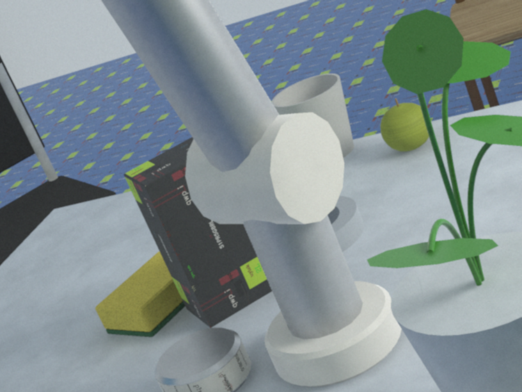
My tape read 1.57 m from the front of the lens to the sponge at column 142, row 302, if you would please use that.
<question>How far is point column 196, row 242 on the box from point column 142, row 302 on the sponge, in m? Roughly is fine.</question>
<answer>0.14</answer>
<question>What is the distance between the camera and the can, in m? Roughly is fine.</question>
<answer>1.33</answer>
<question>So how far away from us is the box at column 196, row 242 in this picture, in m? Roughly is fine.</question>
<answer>1.49</answer>
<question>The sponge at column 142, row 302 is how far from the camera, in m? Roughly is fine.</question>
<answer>1.57</answer>
